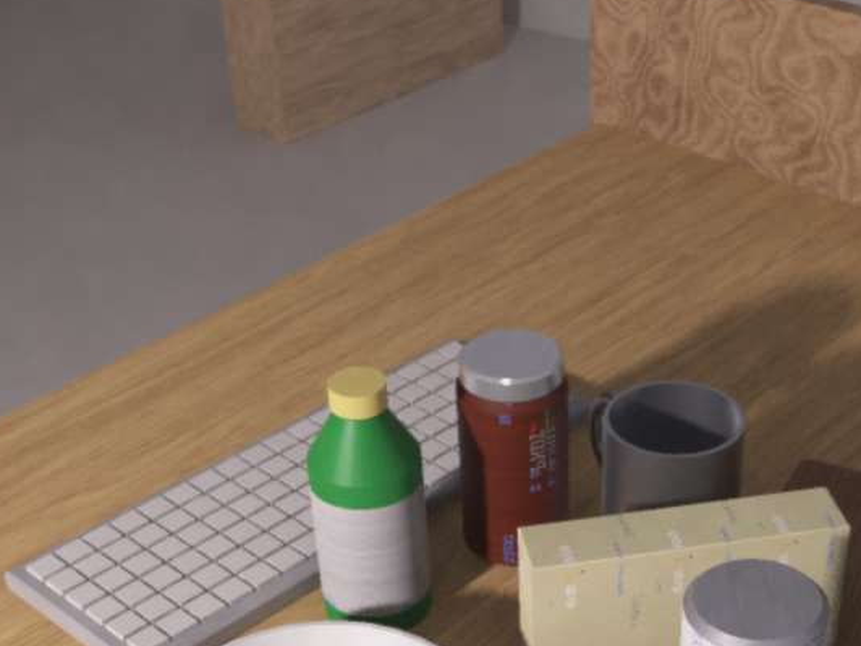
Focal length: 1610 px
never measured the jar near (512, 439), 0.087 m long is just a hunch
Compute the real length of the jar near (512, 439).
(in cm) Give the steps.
Depth: about 90.7 cm
Opposite edges: (509, 329), (516, 565)
Apparent span = sqrt((516 - 509)^2 + (565 - 329)^2) = 236 px
Real span = depth * apparent span / focal length = 90.7 * 236 / 1610 = 13.3 cm
